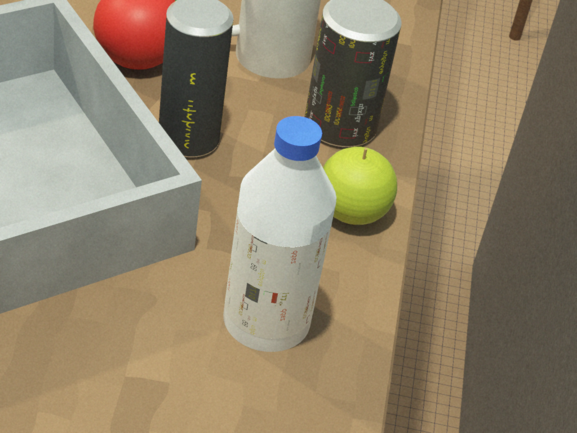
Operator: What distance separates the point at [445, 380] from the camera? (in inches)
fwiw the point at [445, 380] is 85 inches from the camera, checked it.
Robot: 85 inches.
